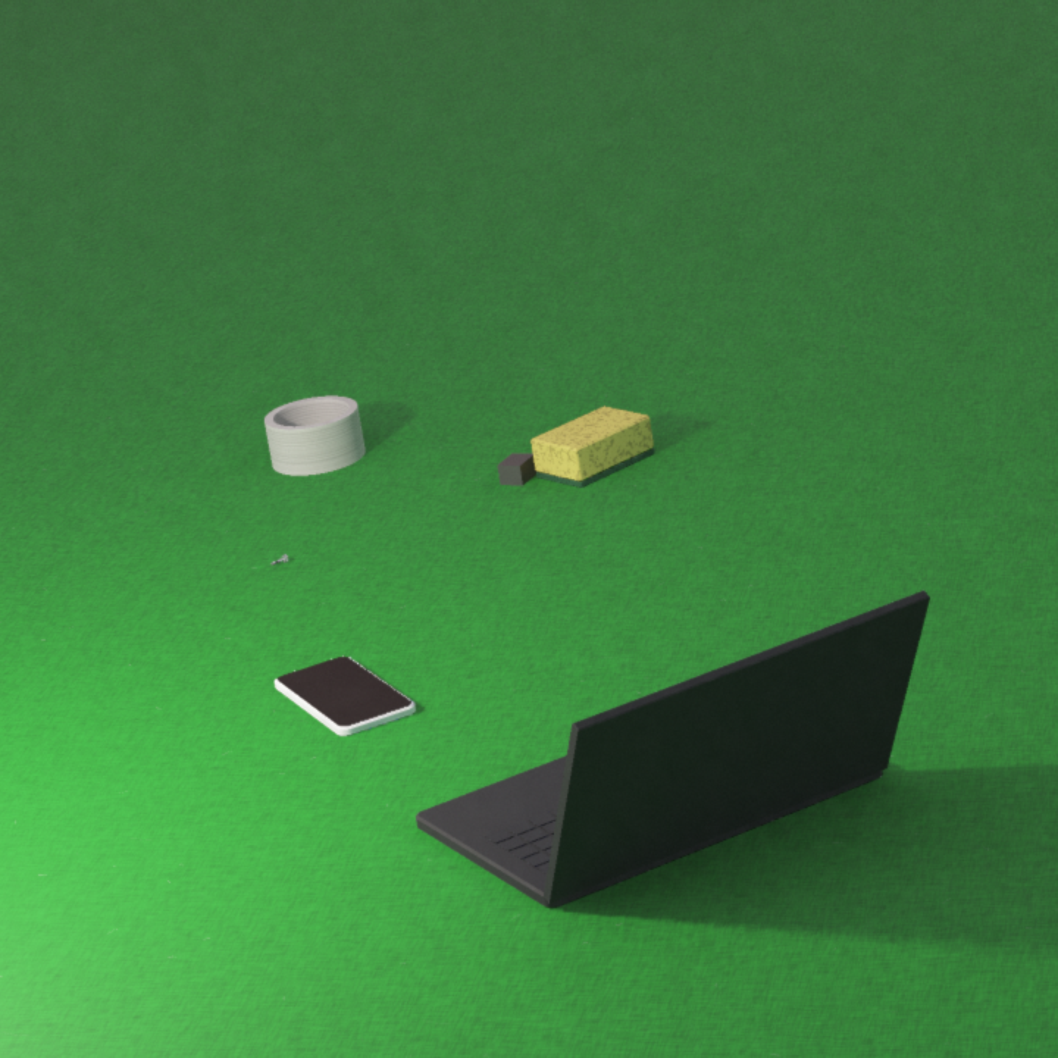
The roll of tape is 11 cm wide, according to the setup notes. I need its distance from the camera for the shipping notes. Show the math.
Actual span = 11.0 cm (as stated)
Opposite edges: (270, 444), (361, 427)
Span in the image = √((361 - 270)² + (444 - 427)²) = 93 px
Focal length ≈ 3830 px
Depth = focal length × actual span / span in the image = 3830 × 11.0 / 93 = 453.0 cm
